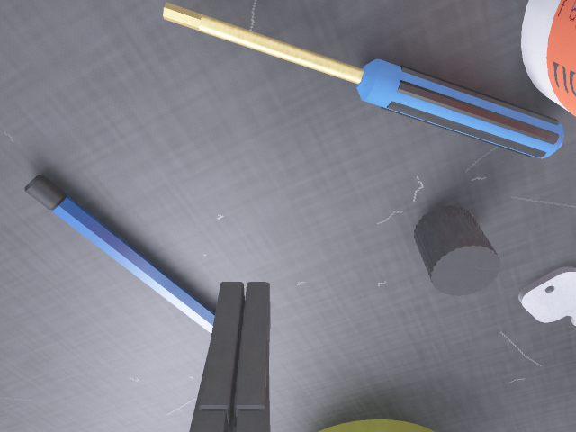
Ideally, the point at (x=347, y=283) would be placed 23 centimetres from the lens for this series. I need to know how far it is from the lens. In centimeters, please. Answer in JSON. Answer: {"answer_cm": 17.9}
